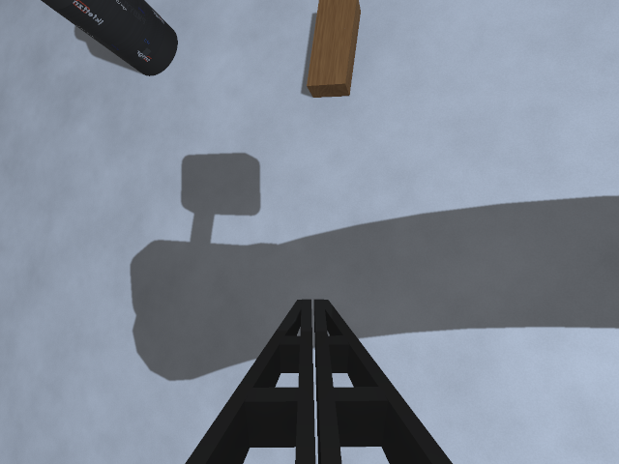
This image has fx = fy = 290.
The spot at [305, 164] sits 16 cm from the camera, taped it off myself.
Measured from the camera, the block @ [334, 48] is 15 cm away.
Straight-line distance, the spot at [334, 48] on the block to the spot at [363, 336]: 14.4 cm.
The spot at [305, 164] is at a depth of 16 cm.
